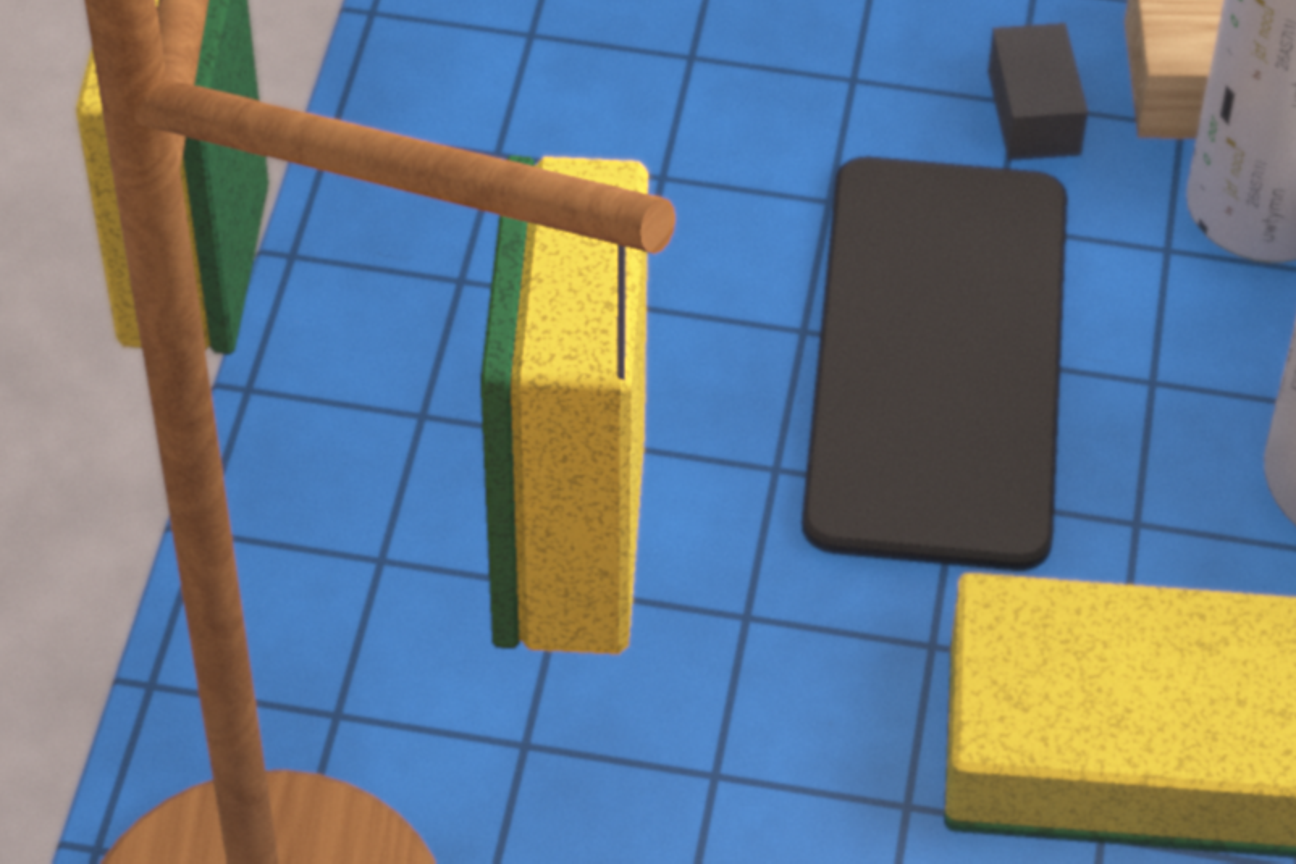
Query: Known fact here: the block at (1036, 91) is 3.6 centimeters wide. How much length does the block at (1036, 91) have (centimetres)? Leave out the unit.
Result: 5.7
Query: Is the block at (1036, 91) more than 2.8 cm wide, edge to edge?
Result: yes
